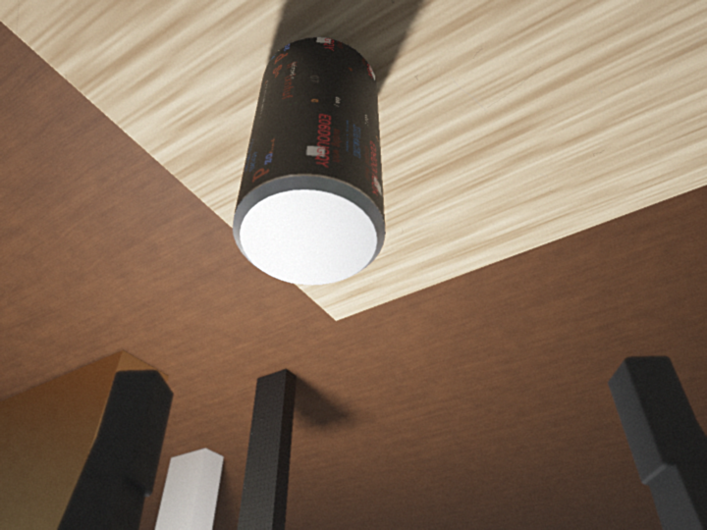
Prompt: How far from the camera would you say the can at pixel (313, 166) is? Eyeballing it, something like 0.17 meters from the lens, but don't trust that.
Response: 0.211 meters

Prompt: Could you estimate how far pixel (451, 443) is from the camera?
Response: 2.556 meters

